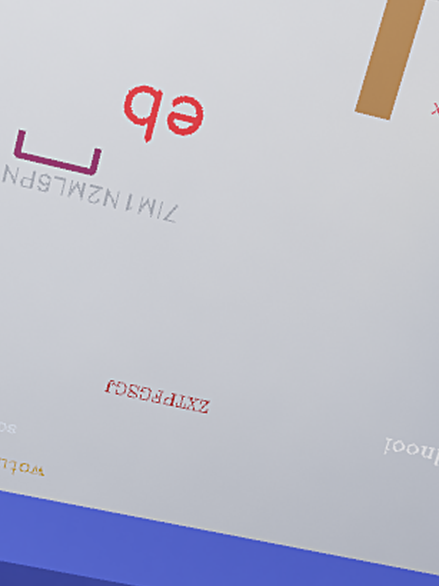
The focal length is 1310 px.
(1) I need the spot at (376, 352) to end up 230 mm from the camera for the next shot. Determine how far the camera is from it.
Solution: 360 mm
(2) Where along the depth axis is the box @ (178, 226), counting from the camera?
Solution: 345 mm
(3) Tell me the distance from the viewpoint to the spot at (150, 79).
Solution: 331 mm
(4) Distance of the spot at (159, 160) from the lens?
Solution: 338 mm
